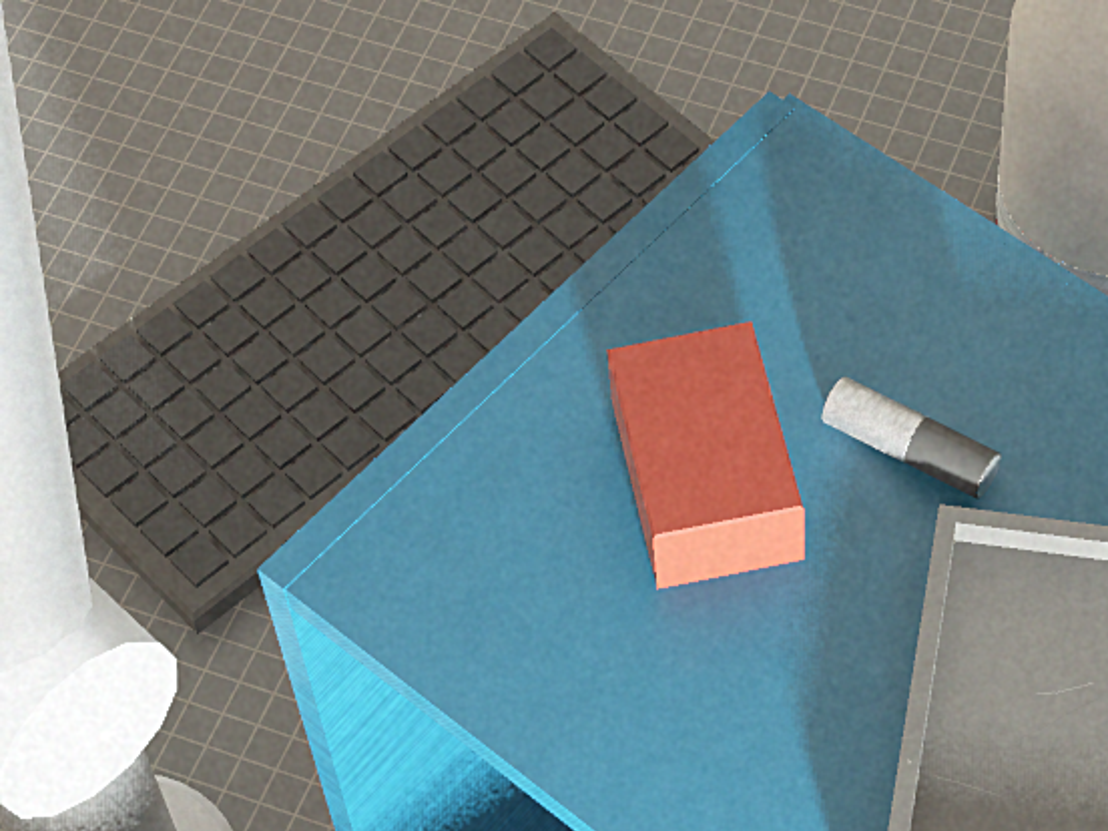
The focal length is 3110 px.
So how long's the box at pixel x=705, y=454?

6.8 cm

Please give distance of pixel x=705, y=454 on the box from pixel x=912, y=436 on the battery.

6 cm

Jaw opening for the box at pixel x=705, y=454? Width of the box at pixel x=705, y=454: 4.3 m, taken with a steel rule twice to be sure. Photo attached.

It looks closer to 4.3 cm, so I'd double-check that 4.3 m.

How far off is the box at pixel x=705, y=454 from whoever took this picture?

84.4 cm

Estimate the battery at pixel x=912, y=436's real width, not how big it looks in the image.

1.4 cm

